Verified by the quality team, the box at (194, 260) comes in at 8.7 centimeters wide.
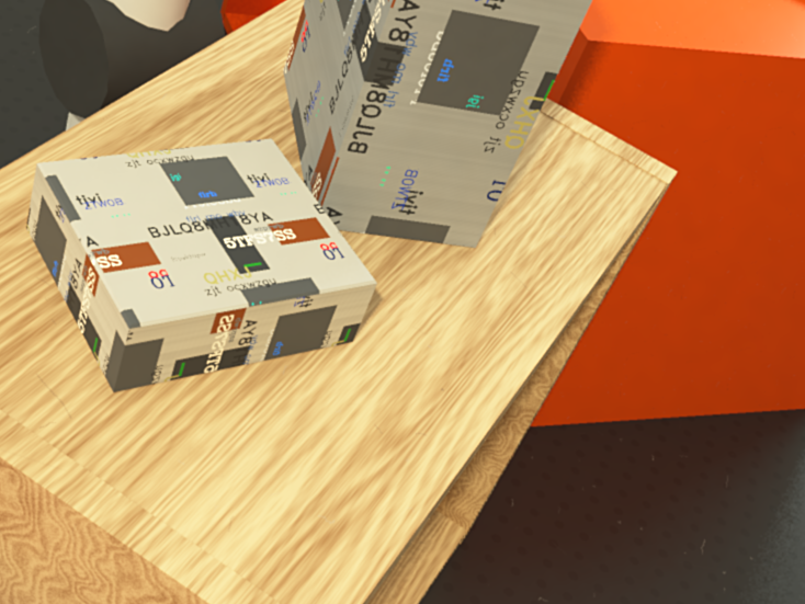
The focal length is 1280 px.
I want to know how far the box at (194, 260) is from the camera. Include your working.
Real size = 8.7 cm (as stated)
Opposite edges: (55, 282), (332, 223)
Apparent size = √((332 - 55)² + (282 - 223)²) = 283 px
Depth = focal length × real size / apparent size = 1280 × 8.7 / 283 = 39.3 cm
